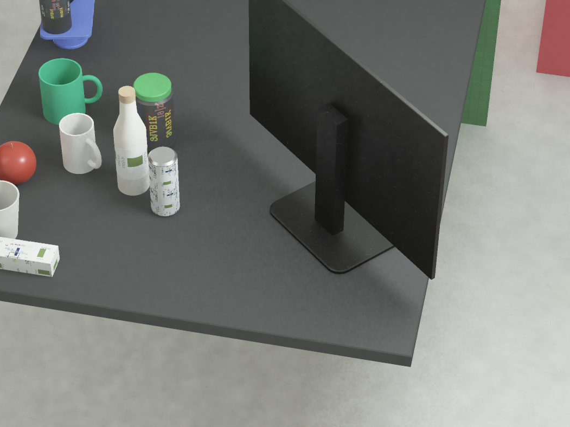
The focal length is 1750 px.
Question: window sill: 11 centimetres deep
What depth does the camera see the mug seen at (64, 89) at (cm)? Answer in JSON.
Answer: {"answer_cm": 335}

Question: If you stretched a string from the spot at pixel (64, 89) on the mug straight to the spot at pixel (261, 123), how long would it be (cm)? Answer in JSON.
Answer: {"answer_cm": 39}

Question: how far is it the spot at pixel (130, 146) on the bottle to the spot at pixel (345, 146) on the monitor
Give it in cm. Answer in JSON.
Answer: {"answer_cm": 41}

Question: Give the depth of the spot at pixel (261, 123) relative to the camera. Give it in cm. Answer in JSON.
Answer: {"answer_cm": 329}

